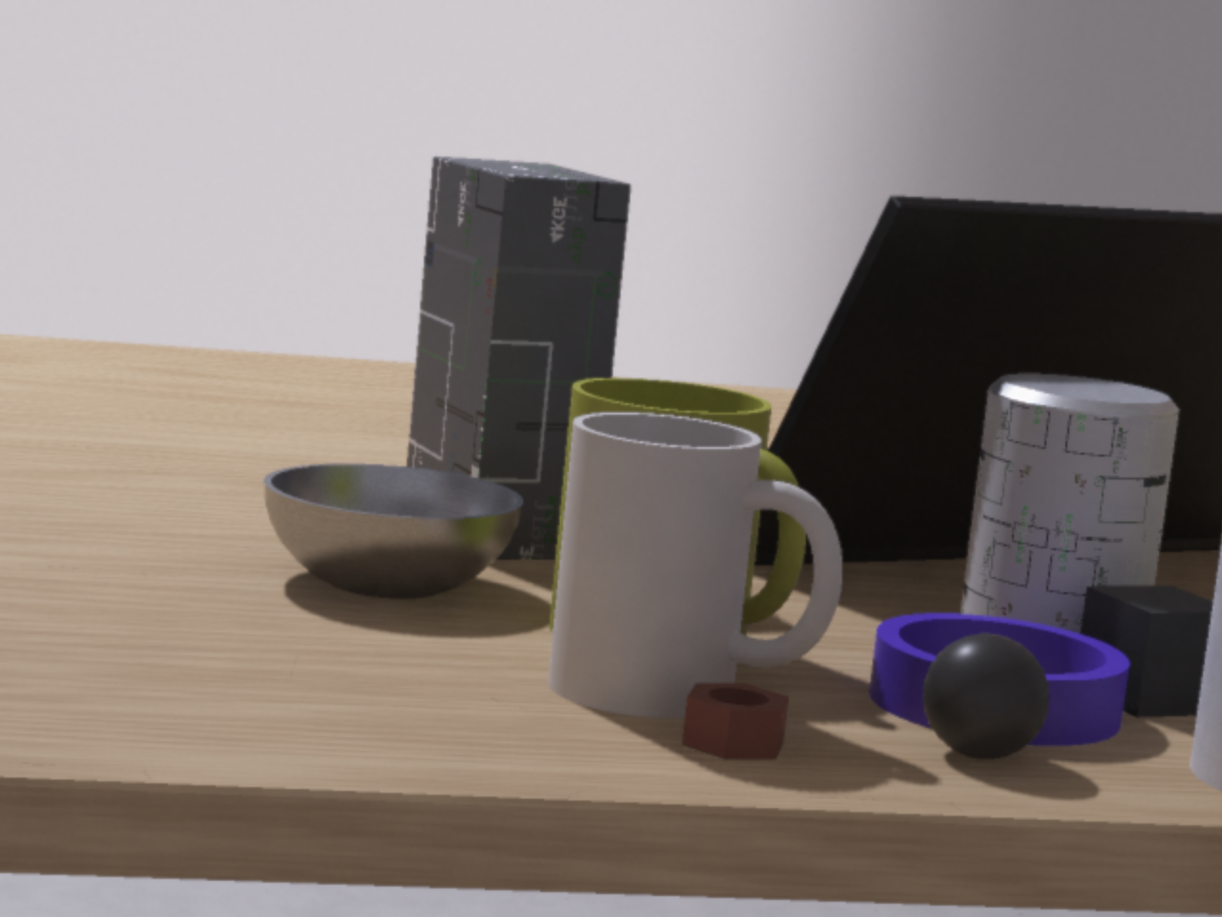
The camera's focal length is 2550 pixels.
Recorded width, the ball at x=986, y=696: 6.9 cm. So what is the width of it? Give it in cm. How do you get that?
Physical span = 6.9 cm (from the question)
There's nothing to calculate: the width is 6.9 cm.
